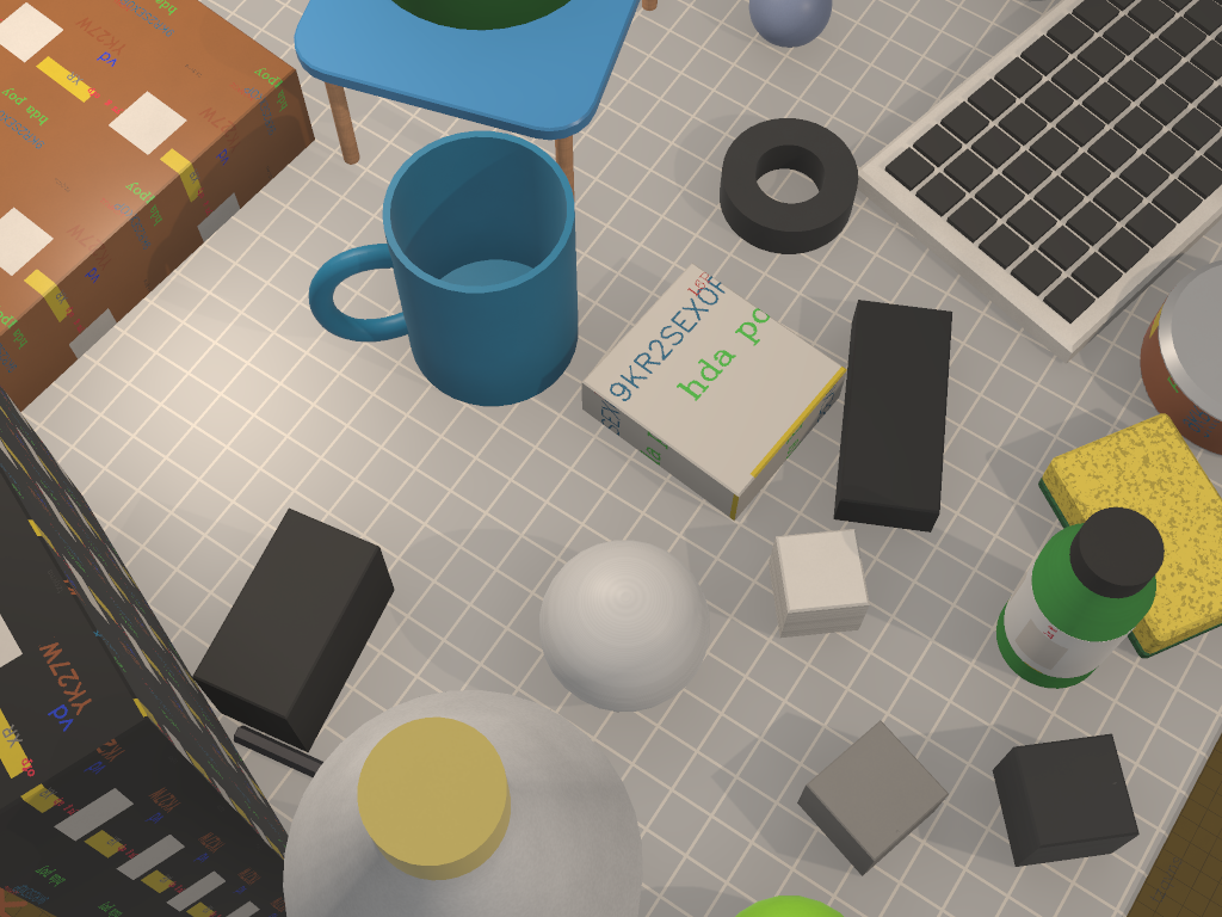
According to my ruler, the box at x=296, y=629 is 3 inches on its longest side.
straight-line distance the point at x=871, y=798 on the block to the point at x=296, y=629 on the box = 7.9 inches
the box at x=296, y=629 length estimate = 3 inches
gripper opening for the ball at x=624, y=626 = 2.3 inches
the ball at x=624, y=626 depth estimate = 21 inches
